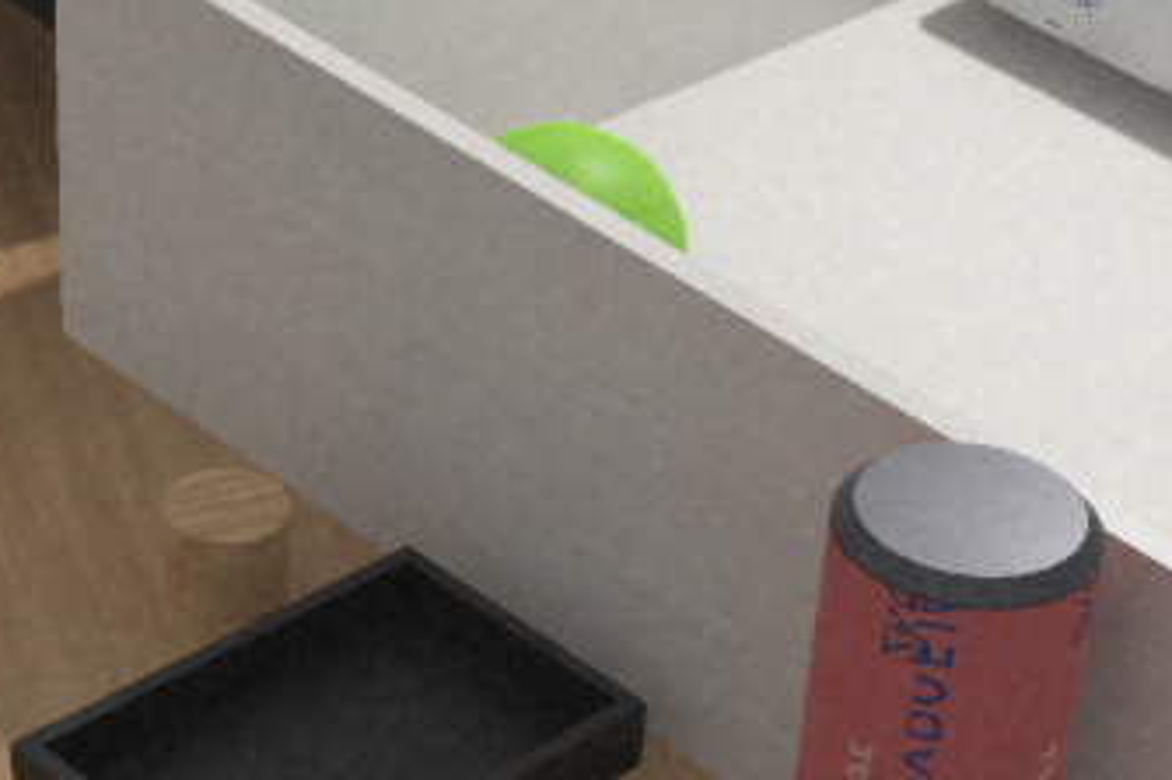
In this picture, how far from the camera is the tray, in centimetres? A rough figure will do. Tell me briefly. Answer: Estimated at 84 centimetres.
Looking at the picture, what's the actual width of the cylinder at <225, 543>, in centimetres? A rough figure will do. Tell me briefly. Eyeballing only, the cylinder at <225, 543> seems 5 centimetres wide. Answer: roughly 3 centimetres
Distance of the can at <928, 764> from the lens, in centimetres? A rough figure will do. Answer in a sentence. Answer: It's 71 centimetres away.
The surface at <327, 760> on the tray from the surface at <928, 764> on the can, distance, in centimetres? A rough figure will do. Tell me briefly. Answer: Roughly 18 centimetres.
